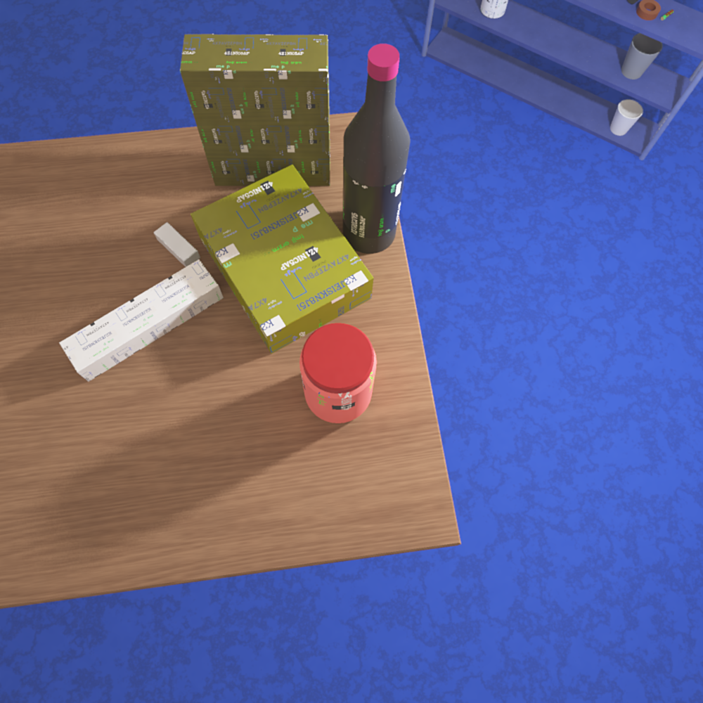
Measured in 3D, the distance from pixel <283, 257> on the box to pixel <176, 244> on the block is 6.3 in.
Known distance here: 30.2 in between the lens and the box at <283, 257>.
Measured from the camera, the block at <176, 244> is 32.1 in away.
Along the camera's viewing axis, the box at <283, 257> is 30.2 in out.
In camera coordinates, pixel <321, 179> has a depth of 34.1 in.
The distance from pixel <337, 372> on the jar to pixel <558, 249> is 55.5 in.
